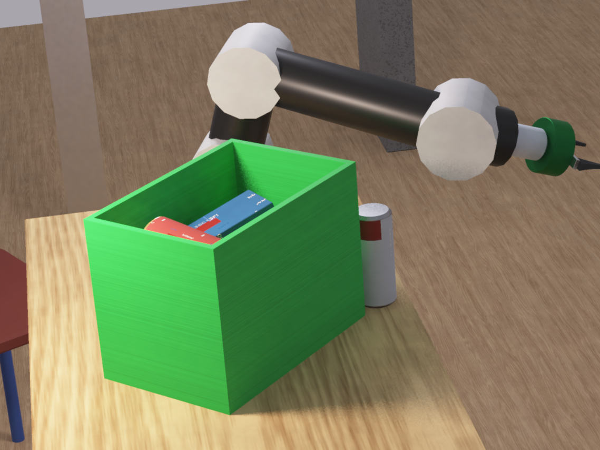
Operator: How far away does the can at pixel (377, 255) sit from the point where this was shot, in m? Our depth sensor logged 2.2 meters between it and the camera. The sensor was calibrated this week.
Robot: 2.2 meters
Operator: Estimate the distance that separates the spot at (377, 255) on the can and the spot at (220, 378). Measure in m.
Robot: 0.31 meters
